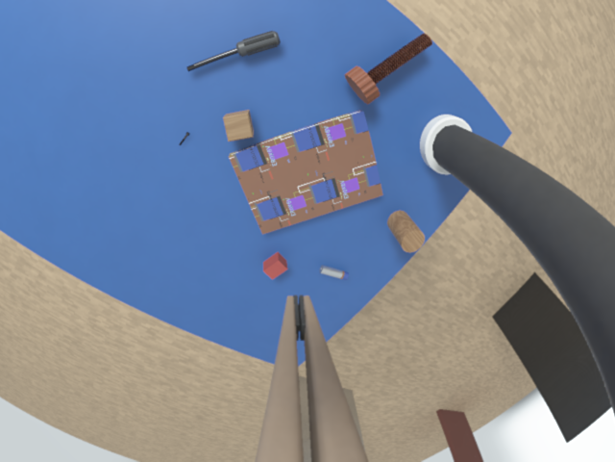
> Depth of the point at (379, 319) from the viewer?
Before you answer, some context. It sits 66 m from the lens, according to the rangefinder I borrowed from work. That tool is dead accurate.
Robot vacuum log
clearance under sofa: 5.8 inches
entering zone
Roughly 66.4 inches. The 66 m figure must have the wrong number or unit.
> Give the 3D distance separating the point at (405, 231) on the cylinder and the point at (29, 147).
About 24 inches
